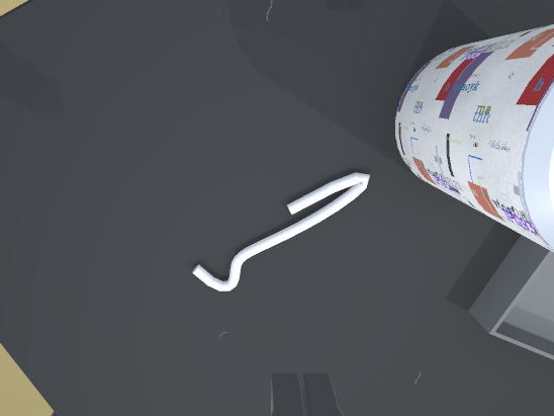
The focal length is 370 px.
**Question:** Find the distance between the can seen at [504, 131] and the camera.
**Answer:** 0.112 metres.

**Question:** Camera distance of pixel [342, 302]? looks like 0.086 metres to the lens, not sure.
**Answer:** 0.237 metres.

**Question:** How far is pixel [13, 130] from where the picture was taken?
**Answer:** 0.197 metres.

